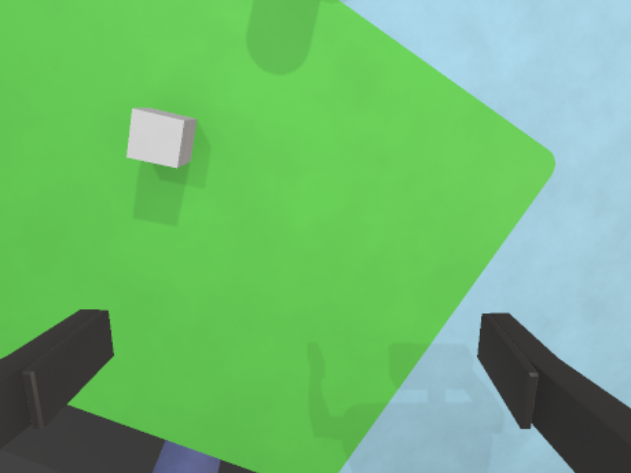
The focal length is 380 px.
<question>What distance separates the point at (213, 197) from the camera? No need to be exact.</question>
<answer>It's about 0.31 m away.</answer>
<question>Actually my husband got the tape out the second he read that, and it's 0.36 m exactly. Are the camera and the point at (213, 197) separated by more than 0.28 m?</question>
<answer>Yep.</answer>
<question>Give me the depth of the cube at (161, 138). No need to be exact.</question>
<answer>The camera is 0.3 m from the cube at (161, 138).</answer>
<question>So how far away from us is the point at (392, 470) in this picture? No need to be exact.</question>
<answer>0.48 m from the camera.</answer>
